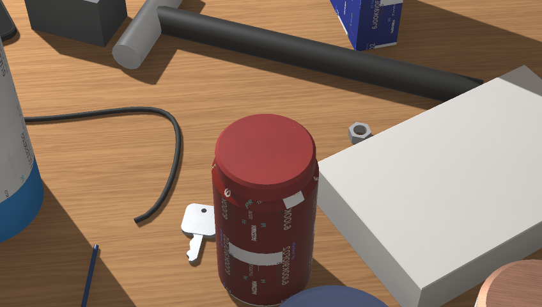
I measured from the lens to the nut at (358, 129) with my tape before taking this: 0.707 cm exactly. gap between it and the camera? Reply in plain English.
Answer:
Roughly 0.707 m. The 0.707 cm figure must have the wrong number or unit.
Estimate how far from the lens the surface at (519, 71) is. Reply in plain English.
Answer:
Around 0.7 m.
